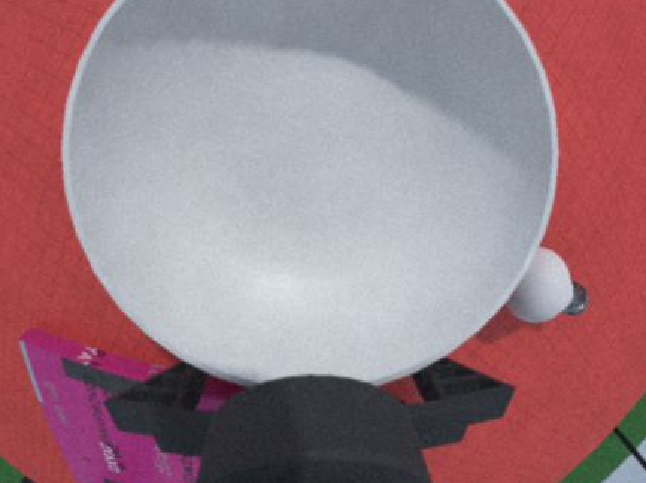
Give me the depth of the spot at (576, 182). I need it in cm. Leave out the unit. 13.2
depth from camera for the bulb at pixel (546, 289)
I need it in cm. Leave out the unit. 11
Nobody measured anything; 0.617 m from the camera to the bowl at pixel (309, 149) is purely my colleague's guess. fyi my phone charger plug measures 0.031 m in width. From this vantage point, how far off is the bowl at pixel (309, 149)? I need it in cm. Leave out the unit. 11.7
